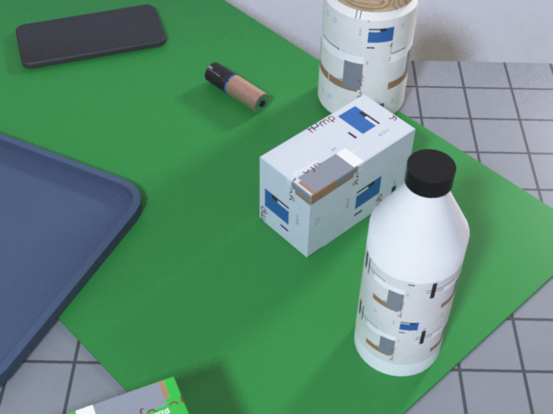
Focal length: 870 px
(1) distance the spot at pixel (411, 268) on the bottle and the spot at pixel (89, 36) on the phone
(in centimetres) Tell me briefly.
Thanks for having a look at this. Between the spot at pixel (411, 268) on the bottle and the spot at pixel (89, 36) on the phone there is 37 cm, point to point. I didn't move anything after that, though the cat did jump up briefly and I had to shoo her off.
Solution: 37 cm
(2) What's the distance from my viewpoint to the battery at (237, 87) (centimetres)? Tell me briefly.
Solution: That's 61.2 cm.
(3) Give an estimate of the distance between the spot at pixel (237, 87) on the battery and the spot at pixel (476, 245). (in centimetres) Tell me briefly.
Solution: I get 20.2 cm.
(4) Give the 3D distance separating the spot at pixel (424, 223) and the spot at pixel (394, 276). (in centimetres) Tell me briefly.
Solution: Straight line: 3.3 cm.
